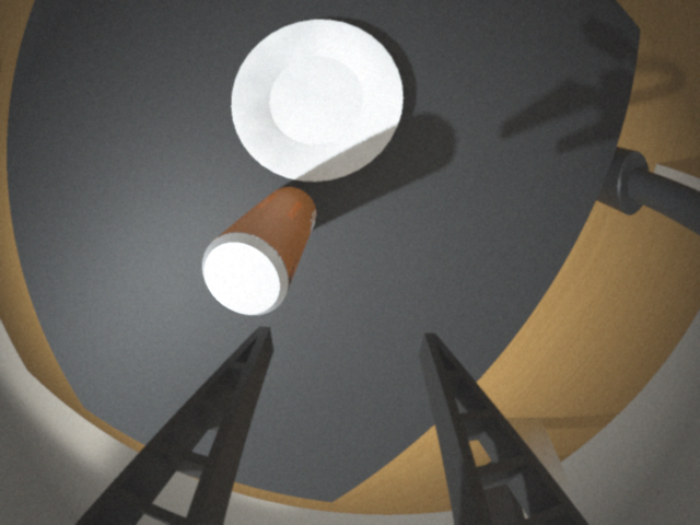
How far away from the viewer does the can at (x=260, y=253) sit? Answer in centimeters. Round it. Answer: Roughly 13 centimetres.
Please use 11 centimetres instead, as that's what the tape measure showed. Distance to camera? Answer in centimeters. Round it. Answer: Based on your figure, 11 centimetres.
